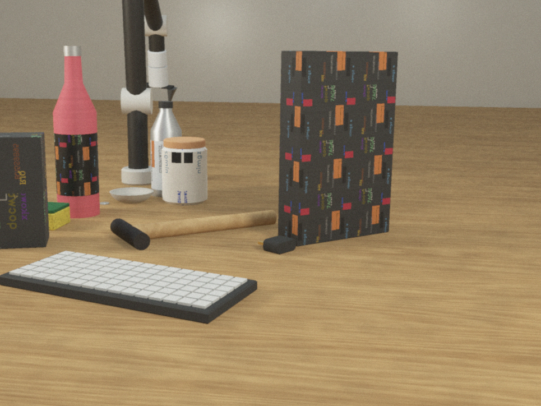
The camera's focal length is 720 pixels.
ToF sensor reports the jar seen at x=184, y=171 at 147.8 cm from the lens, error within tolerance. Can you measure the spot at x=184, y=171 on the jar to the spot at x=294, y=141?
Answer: around 37.8 cm
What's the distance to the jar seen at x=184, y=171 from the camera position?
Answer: 147.8 cm
